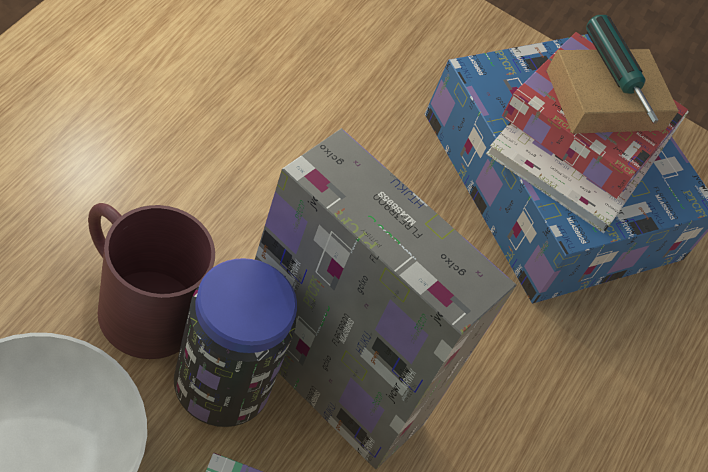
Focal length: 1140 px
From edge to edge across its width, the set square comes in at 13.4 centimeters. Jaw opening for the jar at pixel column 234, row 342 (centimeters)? 7.2cm
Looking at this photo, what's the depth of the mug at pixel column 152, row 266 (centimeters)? 93.2cm
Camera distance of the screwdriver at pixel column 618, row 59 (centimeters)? 95.9cm
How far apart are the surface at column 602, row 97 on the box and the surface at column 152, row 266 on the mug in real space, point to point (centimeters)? 40cm
